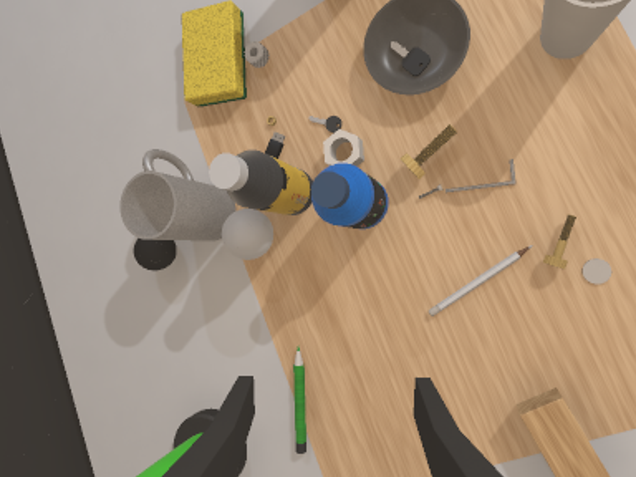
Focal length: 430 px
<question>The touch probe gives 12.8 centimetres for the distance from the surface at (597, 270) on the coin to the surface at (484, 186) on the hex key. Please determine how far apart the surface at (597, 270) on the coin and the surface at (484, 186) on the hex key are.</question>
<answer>12.8 centimetres</answer>
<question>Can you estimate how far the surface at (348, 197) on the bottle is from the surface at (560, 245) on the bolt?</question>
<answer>20.4 centimetres</answer>
